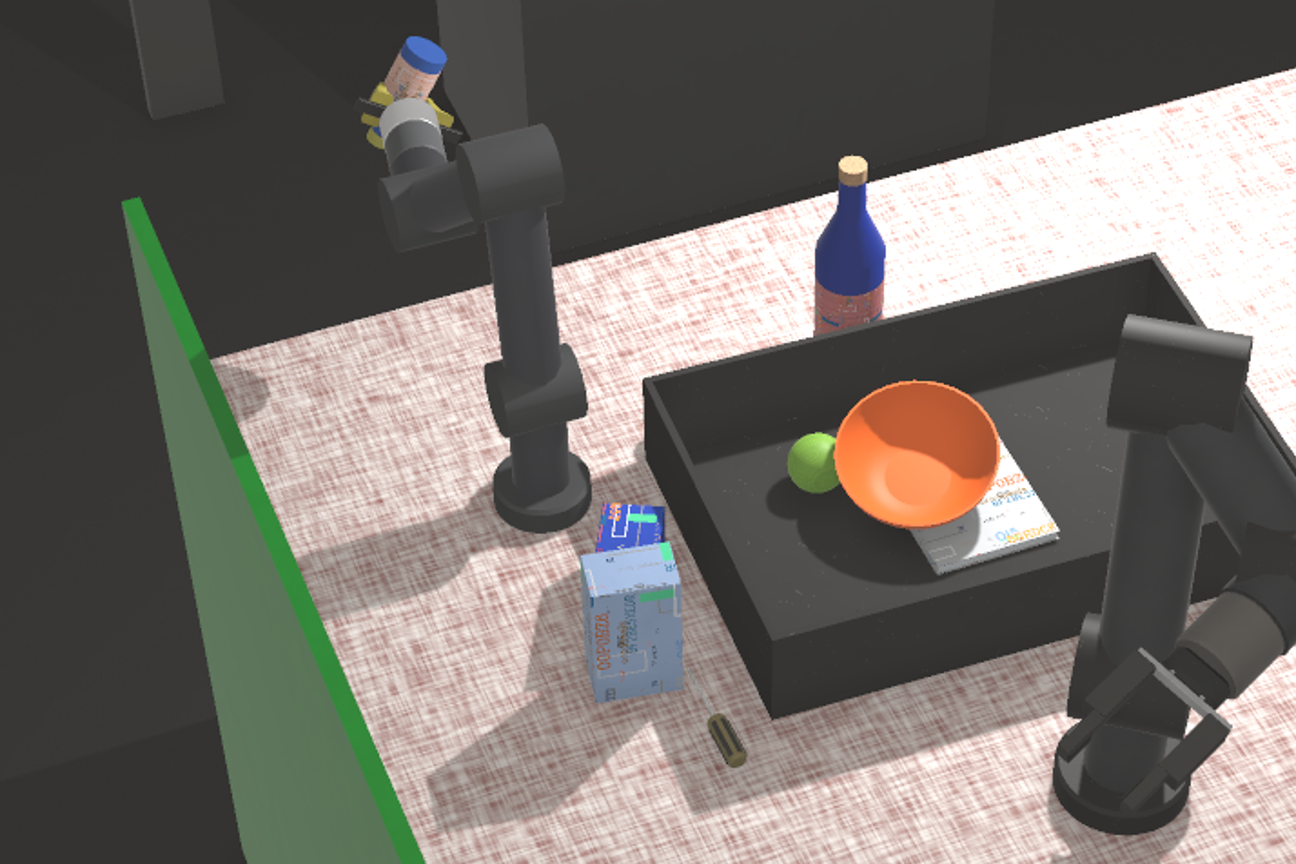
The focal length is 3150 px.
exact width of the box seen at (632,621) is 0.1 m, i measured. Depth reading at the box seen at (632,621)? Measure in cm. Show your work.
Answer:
Actual size ≈ 10.0 cm (your figure)
Endpoints: (585, 625), (681, 619)
Apparent size = sqrt((681 - 585)^2 + (625 - 619)^2) = 96 px
Depth = focal length * actual size / apparent size = 3150 * 10.0 / 96 = 328.1 cm
